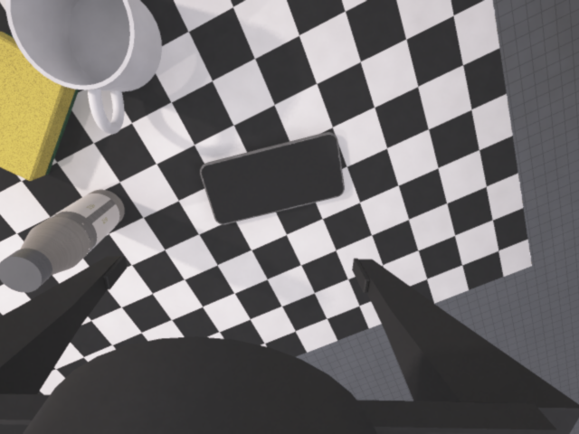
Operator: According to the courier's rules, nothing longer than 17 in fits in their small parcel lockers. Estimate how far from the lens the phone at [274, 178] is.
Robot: That's 13.3 in.
